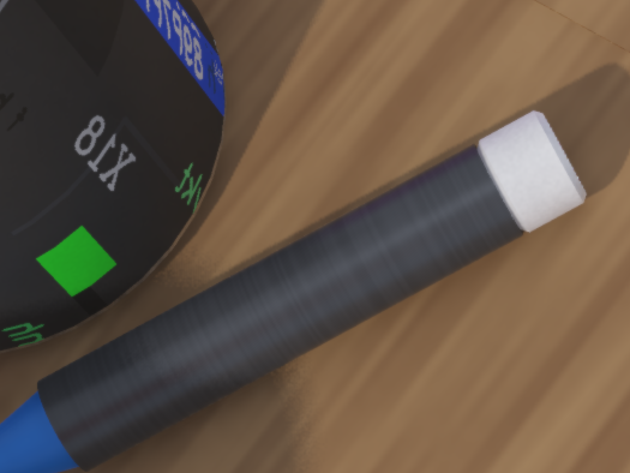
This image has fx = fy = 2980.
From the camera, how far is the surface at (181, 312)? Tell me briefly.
The depth is 44.2 centimetres.
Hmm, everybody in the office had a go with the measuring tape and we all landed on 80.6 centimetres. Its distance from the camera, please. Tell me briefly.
It's 80.6 centimetres.
